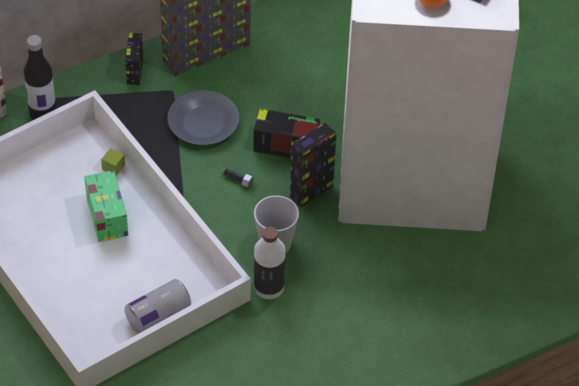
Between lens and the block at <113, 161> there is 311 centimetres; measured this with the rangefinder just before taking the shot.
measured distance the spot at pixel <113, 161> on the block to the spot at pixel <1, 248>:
23 centimetres
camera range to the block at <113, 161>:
311 centimetres
